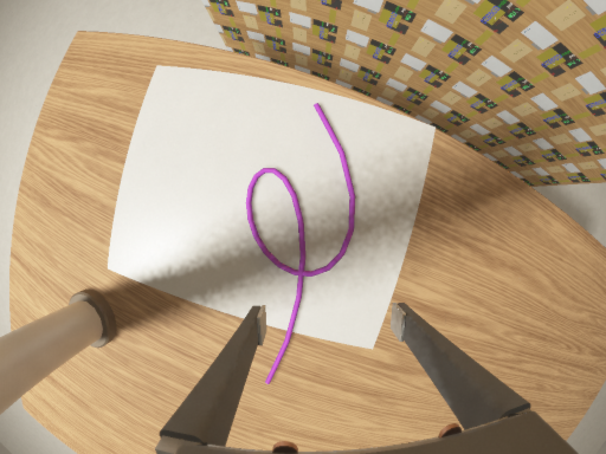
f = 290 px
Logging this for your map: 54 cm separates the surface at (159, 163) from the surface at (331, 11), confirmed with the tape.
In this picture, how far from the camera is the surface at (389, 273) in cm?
33.1 cm
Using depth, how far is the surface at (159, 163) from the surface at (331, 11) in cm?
54 cm
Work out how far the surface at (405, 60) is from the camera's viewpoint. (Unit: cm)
62.9 cm
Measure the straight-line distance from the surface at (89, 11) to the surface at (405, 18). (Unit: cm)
198.3 cm
